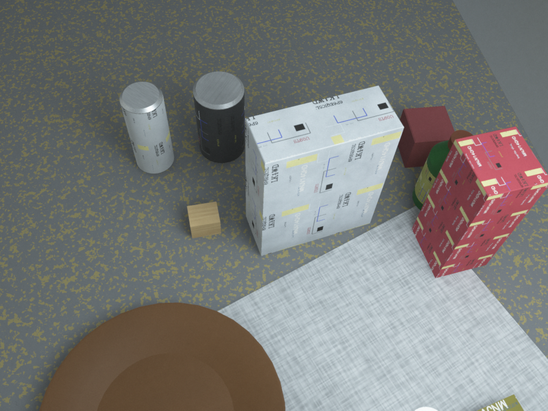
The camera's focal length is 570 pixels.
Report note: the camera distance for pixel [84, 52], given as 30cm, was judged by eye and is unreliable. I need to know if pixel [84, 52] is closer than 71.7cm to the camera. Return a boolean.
False
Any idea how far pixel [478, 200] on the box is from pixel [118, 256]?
Just about 44cm.
